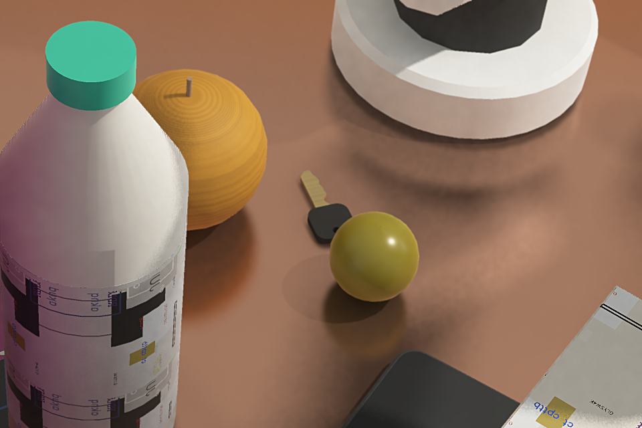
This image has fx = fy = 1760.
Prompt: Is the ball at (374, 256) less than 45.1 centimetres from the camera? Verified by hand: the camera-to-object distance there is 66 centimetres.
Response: no

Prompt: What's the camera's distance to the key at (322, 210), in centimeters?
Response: 71

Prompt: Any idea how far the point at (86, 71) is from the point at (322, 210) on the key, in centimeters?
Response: 22.1

